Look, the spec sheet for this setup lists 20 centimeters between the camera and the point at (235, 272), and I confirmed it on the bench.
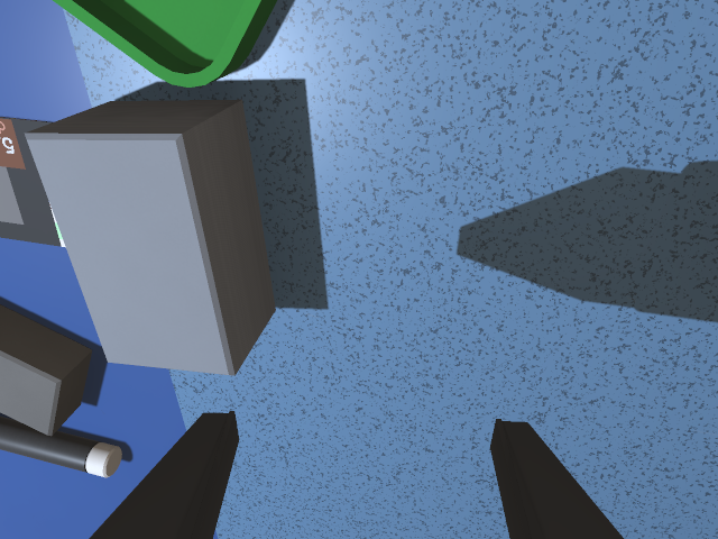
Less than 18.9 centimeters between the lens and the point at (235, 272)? no
